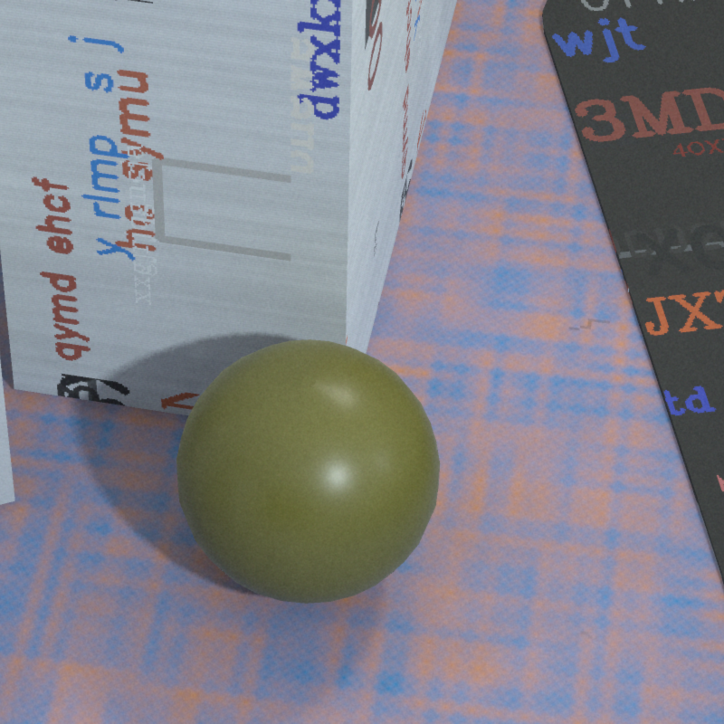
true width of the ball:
1.6 inches
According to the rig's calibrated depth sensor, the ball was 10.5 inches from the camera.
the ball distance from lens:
10.5 inches
